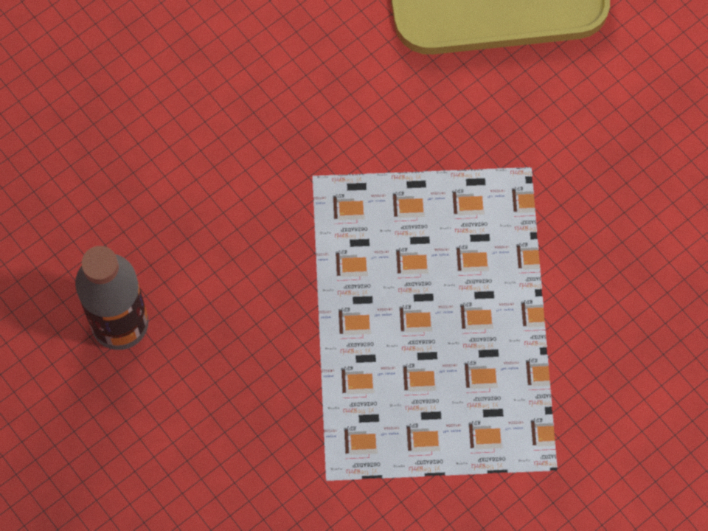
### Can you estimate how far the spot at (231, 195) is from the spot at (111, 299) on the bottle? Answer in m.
0.22 meters

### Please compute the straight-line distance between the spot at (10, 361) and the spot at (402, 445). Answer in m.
0.37 meters

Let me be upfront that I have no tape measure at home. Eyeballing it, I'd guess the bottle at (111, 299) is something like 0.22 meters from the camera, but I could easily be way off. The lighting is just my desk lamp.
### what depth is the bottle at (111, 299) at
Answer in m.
1.63 meters

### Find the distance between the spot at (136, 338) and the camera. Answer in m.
1.74 meters

